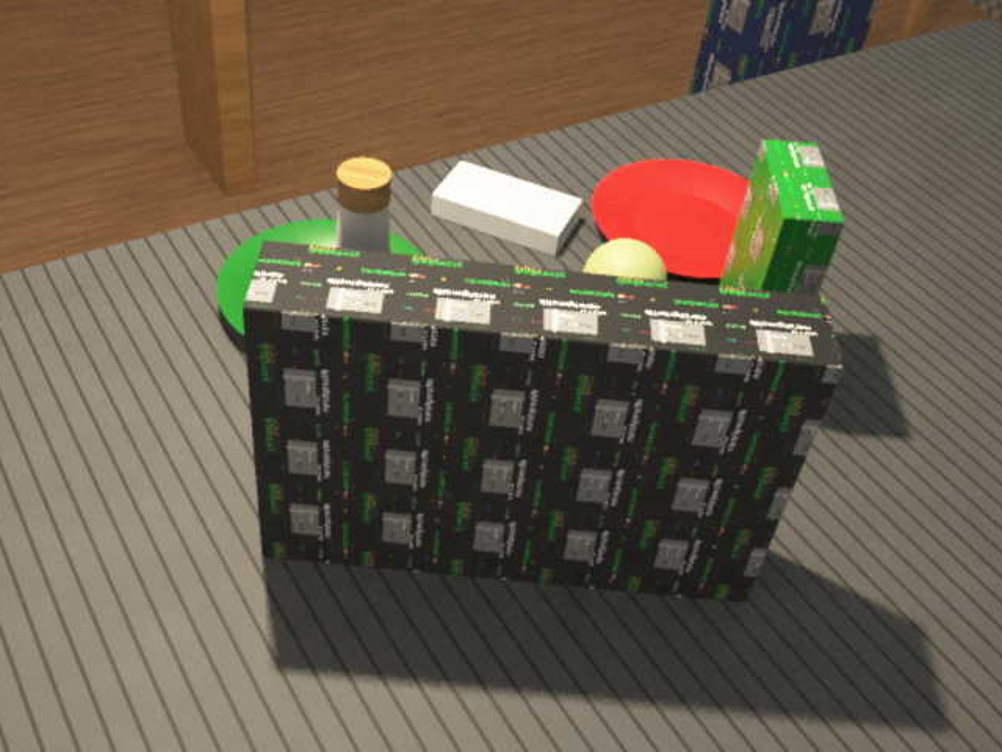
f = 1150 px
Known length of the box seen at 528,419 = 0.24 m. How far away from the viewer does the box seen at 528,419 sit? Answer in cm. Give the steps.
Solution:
Physical size ~ 24.0 cm (your figure)
Edge pixels: (250, 397), (807, 453)
Size in the image = sqrt((807 - 250)**2 + (453 - 397)**2) = 560 px
Depth = focal length * physical size / size in the image = 1150 * 24.0 / 560 = 49.3 cm
